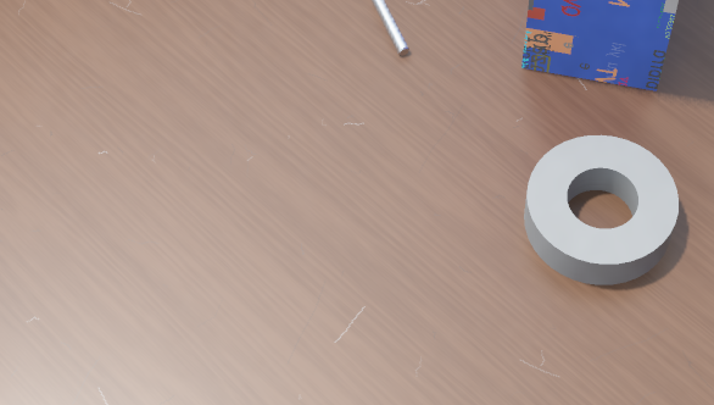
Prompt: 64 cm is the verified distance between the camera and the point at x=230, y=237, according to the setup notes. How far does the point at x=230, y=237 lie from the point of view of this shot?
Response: 64 cm

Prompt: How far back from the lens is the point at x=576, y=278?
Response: 62.4 cm

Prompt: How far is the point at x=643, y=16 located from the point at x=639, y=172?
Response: 6.5 cm

